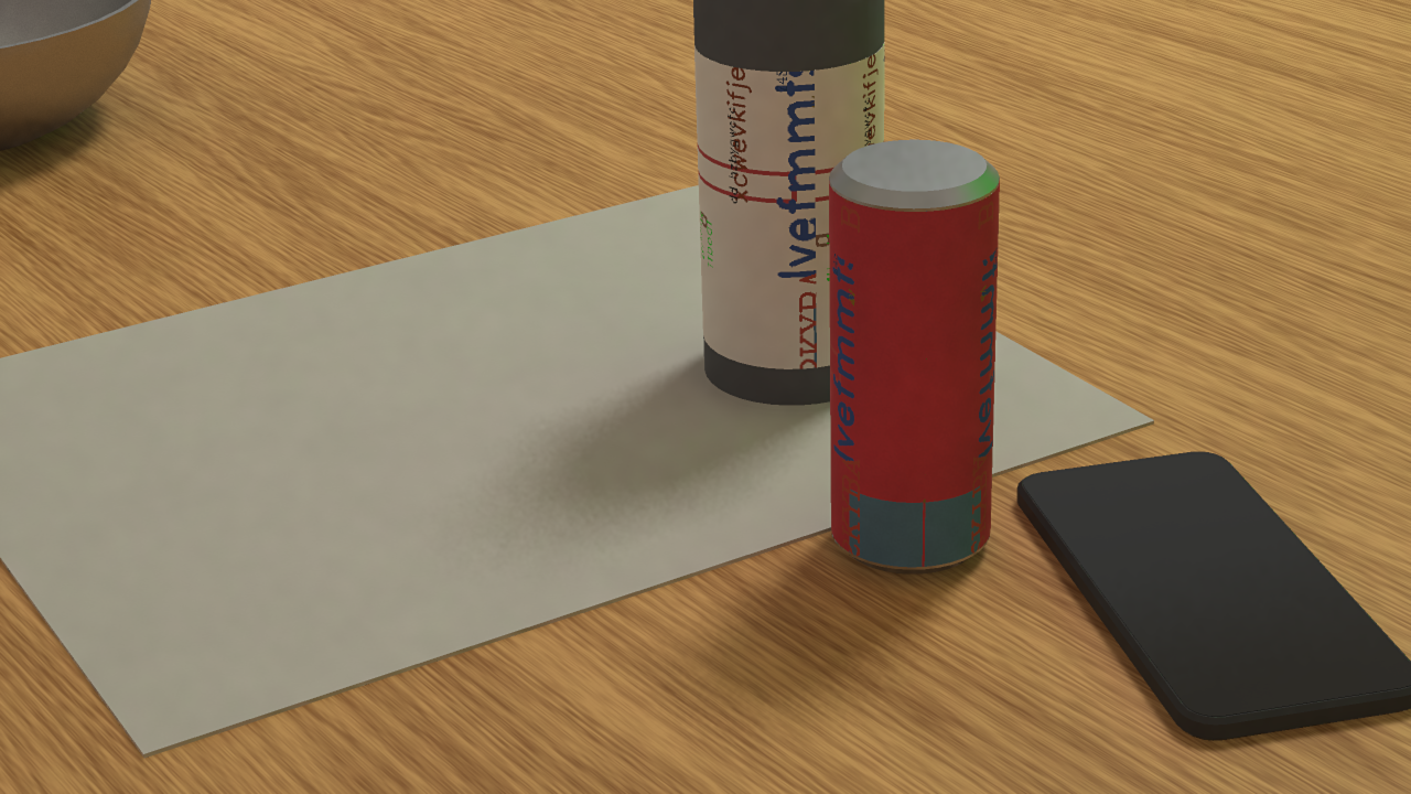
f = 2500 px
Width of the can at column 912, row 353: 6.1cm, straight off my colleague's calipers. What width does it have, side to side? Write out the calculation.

True size ≈ 6.1 cm (given)
There's nothing to calculate: the width is 6.1 cm.
